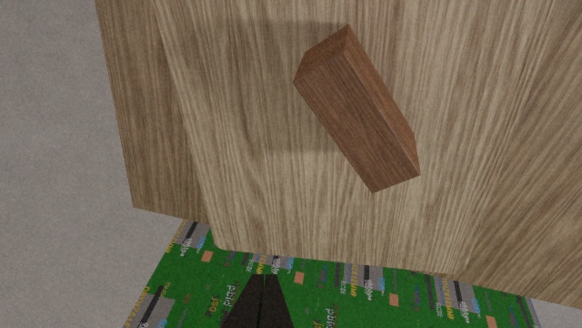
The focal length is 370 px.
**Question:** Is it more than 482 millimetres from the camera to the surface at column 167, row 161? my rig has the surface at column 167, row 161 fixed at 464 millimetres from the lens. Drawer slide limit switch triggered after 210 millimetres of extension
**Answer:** no

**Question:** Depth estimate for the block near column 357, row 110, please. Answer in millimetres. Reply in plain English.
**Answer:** 297 millimetres.

